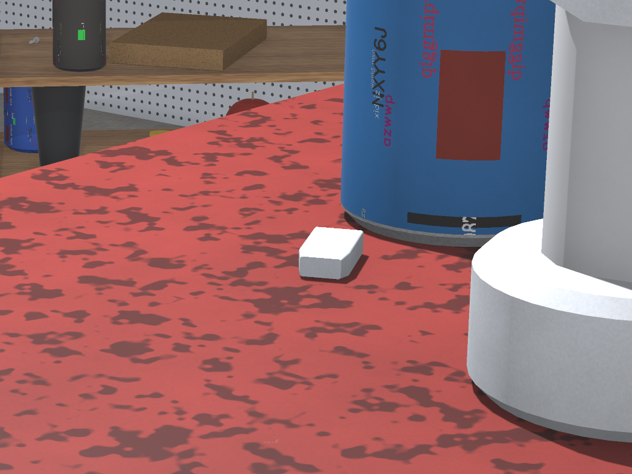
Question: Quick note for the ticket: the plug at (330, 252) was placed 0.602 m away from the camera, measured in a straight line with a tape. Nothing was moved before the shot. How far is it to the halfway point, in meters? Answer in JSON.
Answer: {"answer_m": 0.301}

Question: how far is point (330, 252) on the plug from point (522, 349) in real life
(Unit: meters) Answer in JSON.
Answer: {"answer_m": 0.123}

